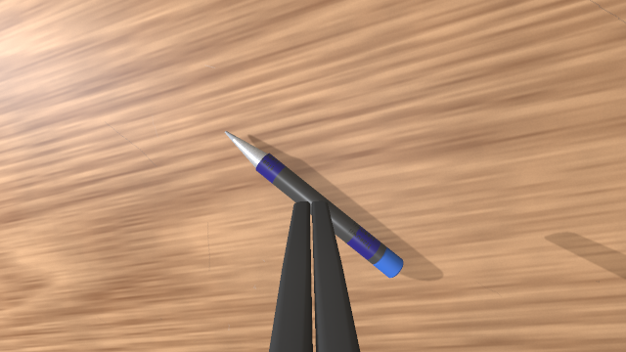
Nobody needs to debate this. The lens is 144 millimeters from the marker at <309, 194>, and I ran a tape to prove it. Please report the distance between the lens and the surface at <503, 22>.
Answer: 126 millimeters
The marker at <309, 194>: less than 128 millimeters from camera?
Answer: No
